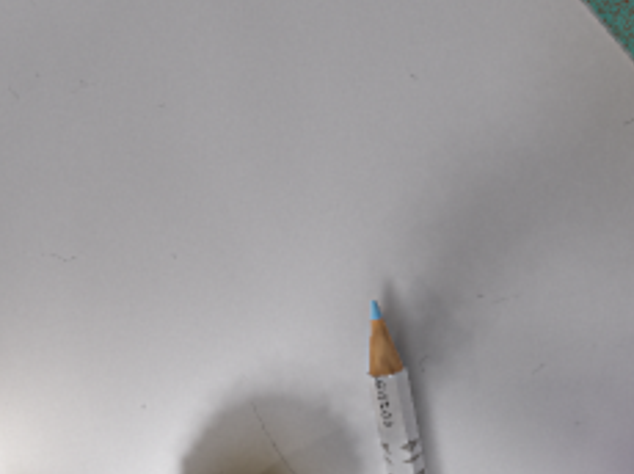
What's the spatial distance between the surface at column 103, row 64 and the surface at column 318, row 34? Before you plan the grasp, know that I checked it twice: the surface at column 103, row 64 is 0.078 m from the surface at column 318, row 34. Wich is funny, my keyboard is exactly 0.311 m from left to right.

0.078 m.

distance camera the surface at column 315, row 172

Approximately 0.183 m.

